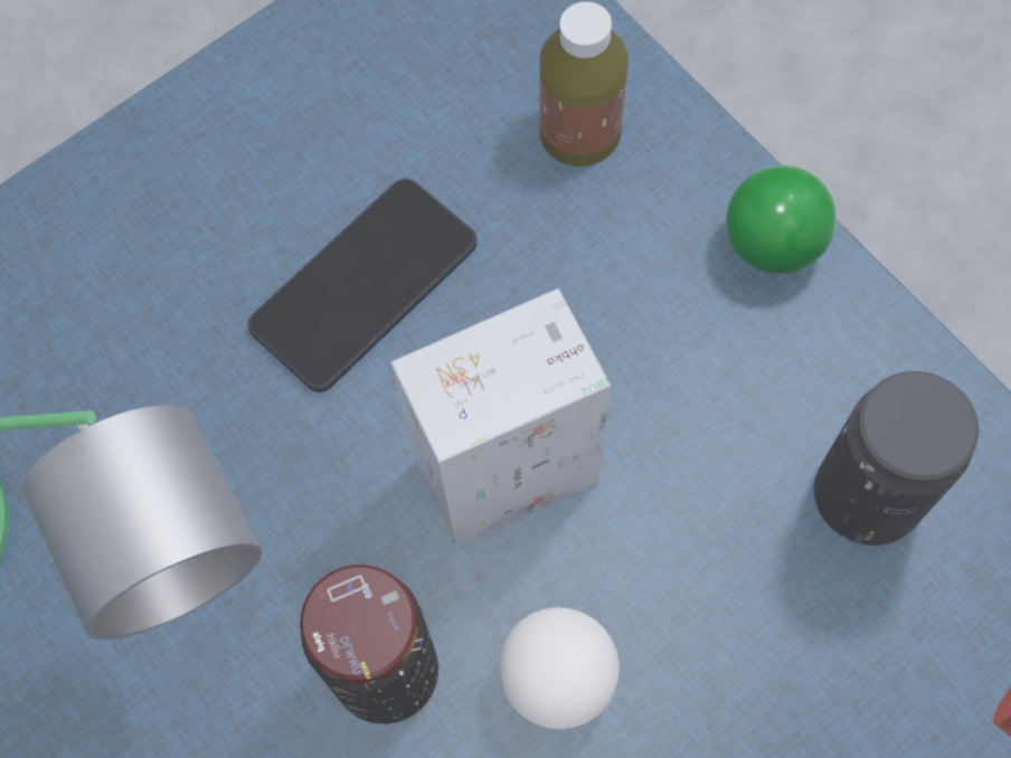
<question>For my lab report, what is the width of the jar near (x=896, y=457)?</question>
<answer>0.063 m.</answer>
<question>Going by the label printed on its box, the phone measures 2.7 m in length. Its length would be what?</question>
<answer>About 0.149 m, going by the photo. Is 2.7 m a typo?</answer>
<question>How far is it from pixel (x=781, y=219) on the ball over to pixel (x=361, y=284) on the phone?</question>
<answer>0.263 m.</answer>
